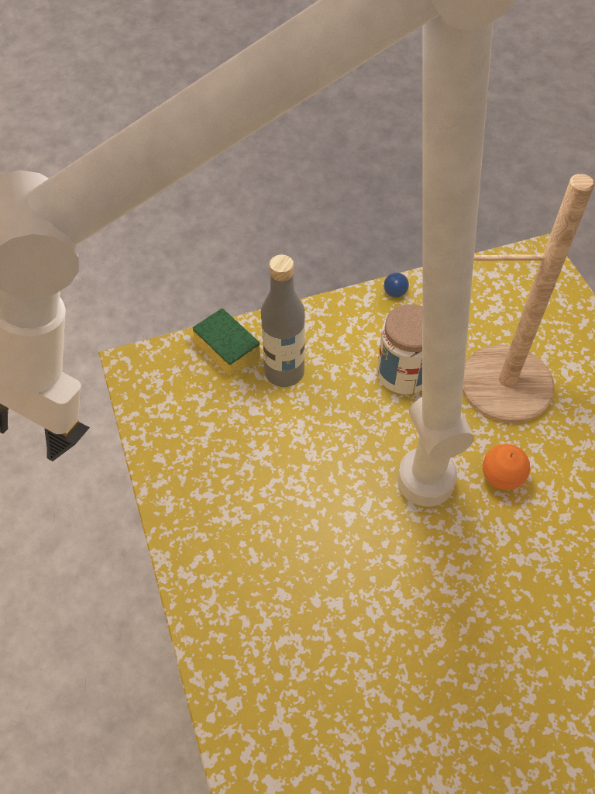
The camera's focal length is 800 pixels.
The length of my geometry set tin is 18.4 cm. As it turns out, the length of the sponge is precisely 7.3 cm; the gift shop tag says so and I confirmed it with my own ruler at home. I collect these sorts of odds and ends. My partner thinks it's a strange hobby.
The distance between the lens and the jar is 82.8 cm.
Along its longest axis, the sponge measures 7.3 cm.
